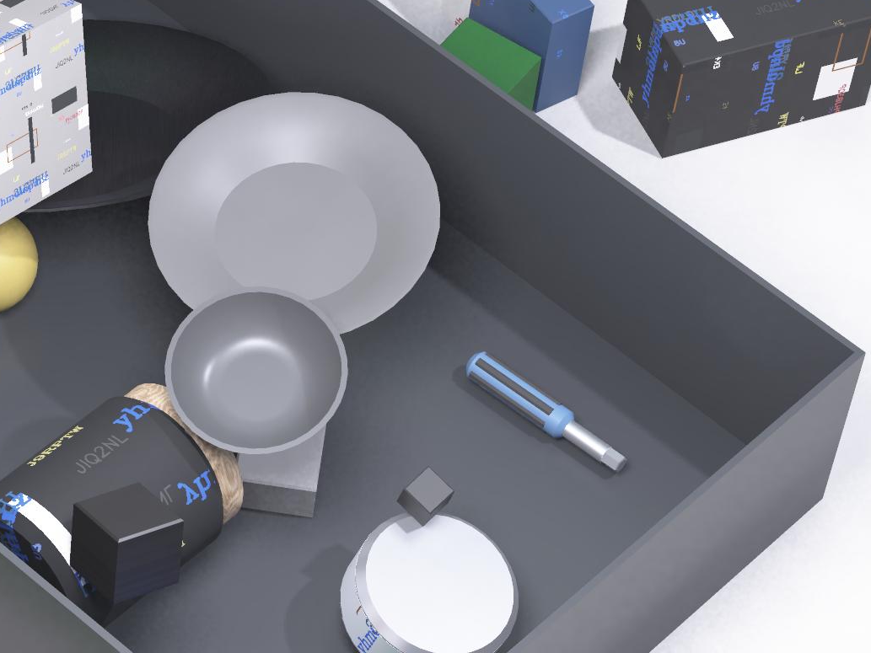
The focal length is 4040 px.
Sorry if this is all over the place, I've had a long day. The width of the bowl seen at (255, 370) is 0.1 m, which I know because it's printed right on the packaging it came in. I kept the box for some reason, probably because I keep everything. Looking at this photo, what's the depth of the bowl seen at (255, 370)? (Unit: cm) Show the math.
Real span ≈ 10.0 cm (from the question)
Endpoints: (165, 370), (346, 370)
Span in the image = 346 − 165 = 181 px
Distance = focal length × real span / span in the image = 4040 × 10.0 / 181 = 223.2 cm
